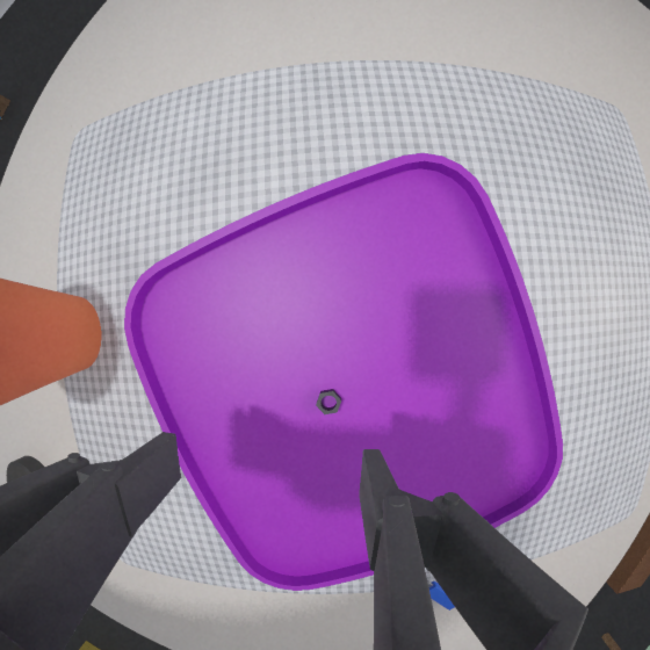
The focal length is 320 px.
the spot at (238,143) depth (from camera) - 185 millimetres
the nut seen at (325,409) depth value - 180 millimetres
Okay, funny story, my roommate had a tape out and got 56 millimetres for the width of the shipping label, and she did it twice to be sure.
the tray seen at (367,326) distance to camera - 182 millimetres
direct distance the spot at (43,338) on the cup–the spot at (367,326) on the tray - 188 millimetres
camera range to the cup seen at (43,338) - 132 millimetres
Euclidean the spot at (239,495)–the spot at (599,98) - 451 millimetres
